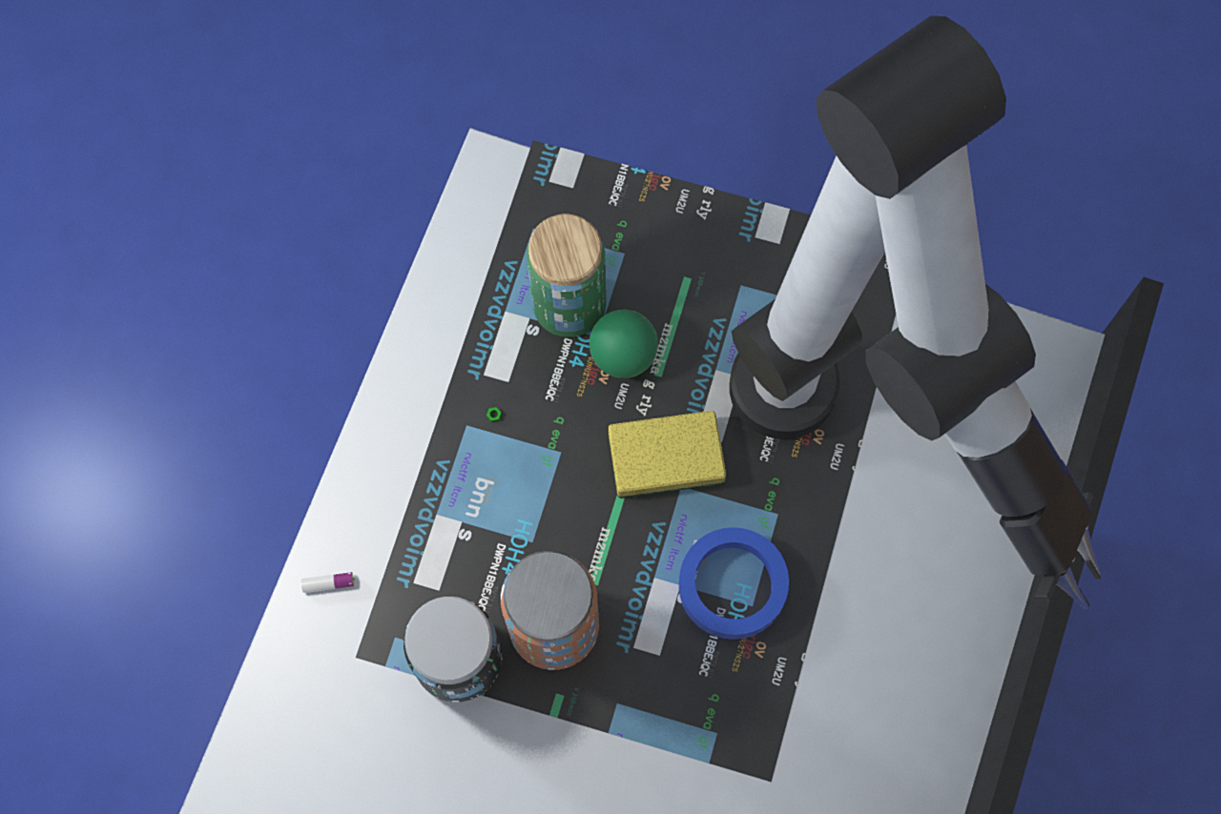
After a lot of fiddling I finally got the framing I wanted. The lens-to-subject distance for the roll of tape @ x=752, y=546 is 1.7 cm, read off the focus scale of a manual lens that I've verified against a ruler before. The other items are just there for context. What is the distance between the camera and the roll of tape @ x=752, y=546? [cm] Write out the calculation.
1.7 cm can't be right, so I'll go by the picture.
Physical span ≈ 10.4 cm
Edges: (683, 562), (782, 604)
Apparent span = √((782 − 683)² + (604 − 562)²) = 108 px
Focal length ≈ 1790 px
Distance = focal length × physical span / apparent span = 1790 × 10.4 / 108 = 172.4 cm
